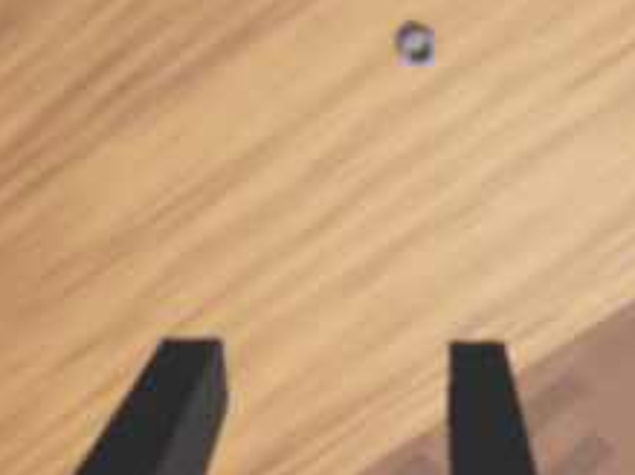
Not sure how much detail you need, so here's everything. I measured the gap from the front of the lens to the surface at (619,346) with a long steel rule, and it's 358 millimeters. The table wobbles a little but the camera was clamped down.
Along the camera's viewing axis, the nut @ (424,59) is 311 millimeters out.
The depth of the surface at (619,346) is 358 millimeters.
